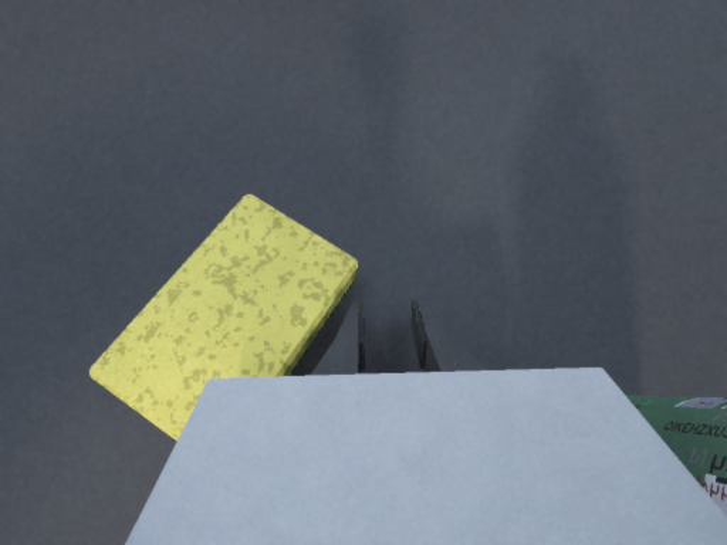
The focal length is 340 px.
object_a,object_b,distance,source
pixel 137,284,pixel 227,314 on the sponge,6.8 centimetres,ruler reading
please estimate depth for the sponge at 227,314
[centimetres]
15.6 centimetres

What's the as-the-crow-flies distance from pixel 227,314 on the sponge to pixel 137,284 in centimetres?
6.8 centimetres

